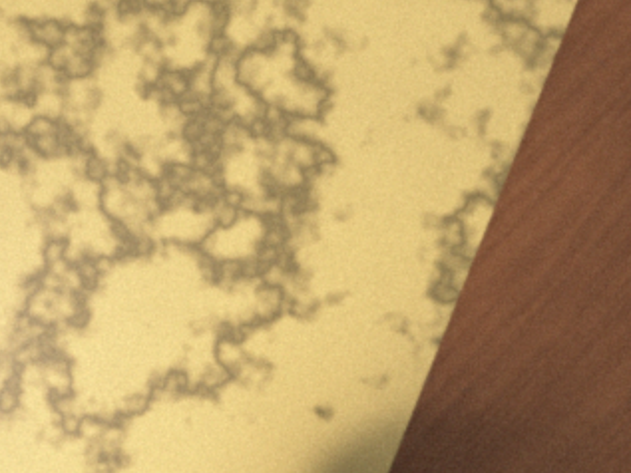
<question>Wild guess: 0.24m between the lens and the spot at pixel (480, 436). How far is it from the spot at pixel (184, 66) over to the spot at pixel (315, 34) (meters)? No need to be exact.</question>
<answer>About 0.03m.</answer>
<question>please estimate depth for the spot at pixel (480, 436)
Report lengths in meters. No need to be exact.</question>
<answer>About 0.21m.</answer>
